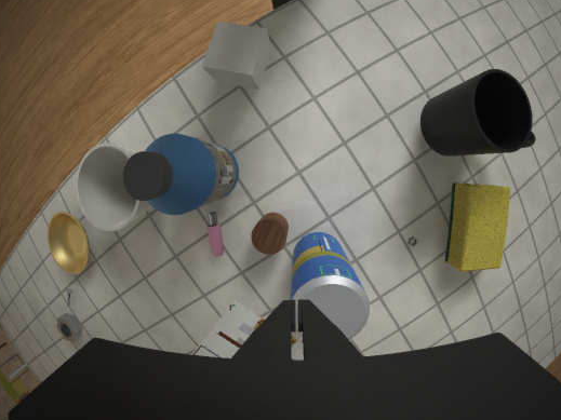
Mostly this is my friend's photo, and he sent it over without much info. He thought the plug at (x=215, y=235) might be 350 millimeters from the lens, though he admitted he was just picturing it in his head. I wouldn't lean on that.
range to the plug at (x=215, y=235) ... 294 millimeters
